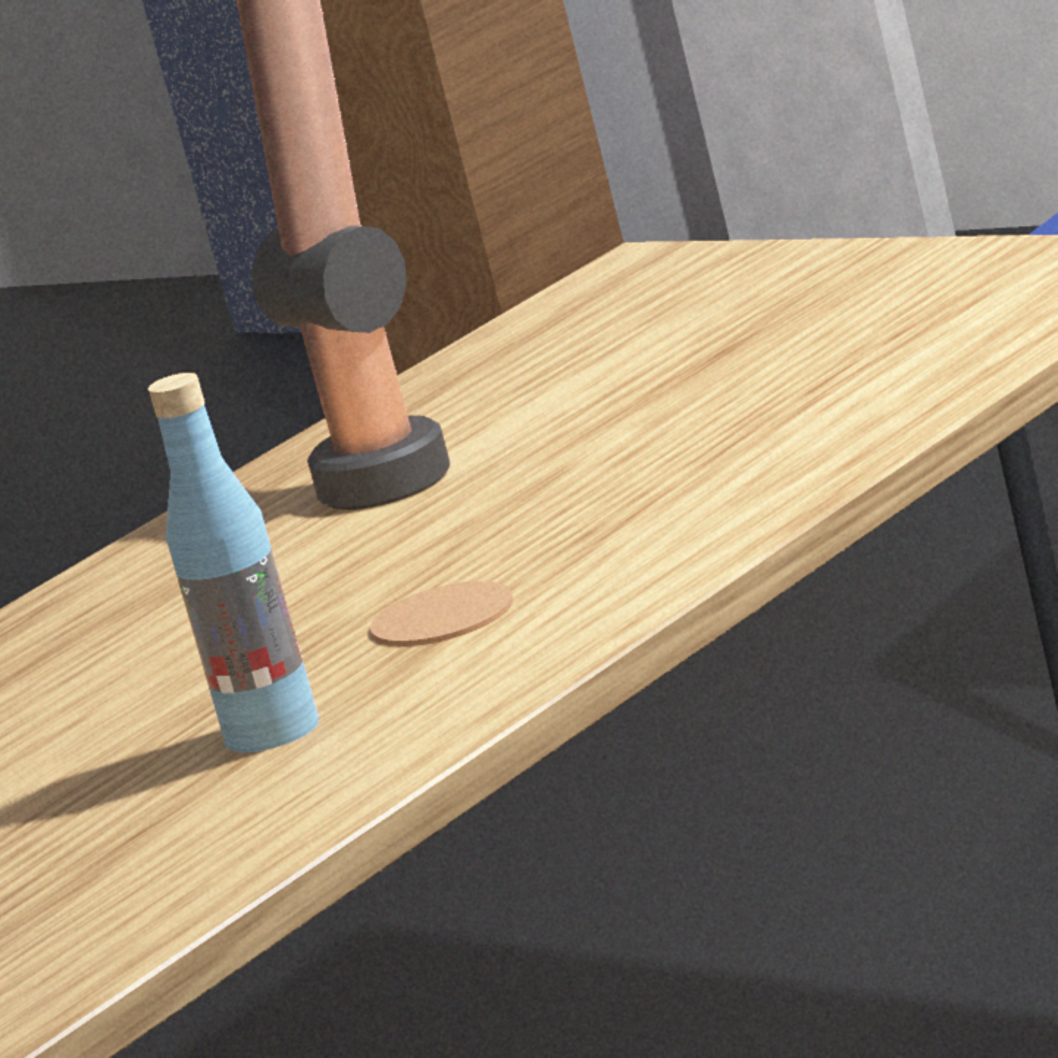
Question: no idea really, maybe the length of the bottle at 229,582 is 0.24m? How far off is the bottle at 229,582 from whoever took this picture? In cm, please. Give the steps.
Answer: Actual span ≈ 23.7 cm
Edge pixels: (170, 376), (276, 746)
Apparent span = √((276 - 170)² + (746 - 376)²) = 385 px
Focal length ≈ 4520 px
Distance from the camera = focal length × actual span / apparent span = 4520 × 23.7 / 385 = 278.2 cm
